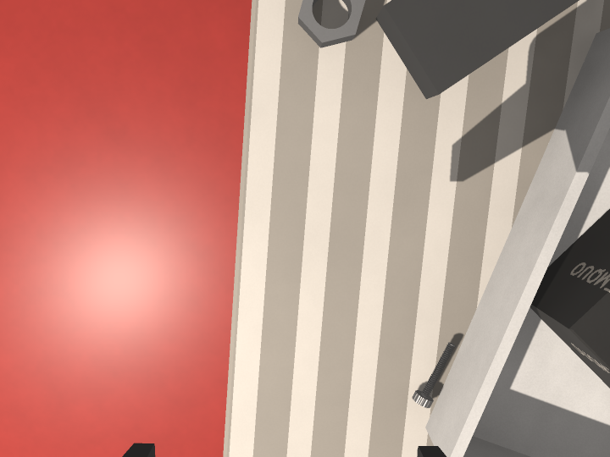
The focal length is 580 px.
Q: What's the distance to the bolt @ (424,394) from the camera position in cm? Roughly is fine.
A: 28
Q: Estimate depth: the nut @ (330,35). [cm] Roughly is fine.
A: 25
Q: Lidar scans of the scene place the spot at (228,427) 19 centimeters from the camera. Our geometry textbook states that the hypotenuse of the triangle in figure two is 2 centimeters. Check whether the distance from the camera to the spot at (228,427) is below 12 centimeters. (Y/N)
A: N
